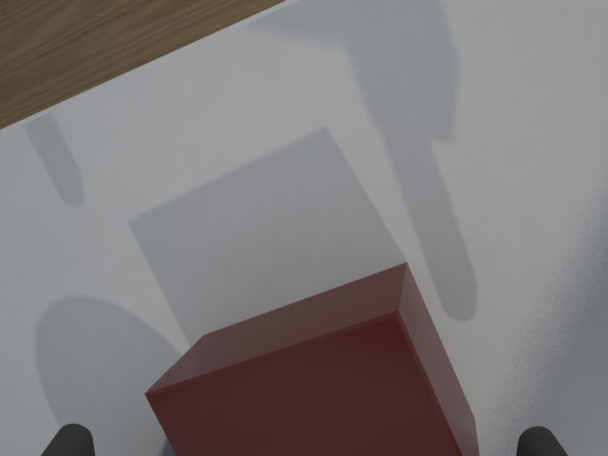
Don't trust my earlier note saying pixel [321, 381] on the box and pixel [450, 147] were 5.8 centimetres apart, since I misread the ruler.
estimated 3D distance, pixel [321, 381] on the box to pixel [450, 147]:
7 centimetres
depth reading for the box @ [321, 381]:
11.8 centimetres
